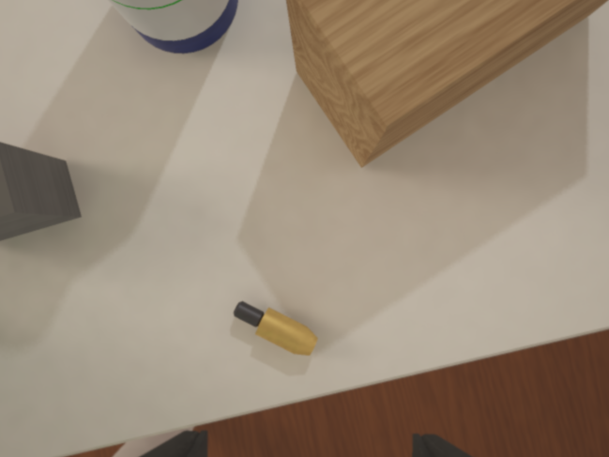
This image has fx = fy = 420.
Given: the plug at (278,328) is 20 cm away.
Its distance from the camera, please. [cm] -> That's 20 centimetres.
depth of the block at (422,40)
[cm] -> 13.4 centimetres from the camera.
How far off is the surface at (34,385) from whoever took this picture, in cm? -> 21.8 centimetres from the camera.
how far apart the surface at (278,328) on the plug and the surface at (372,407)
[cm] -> It comes to 95 centimetres.
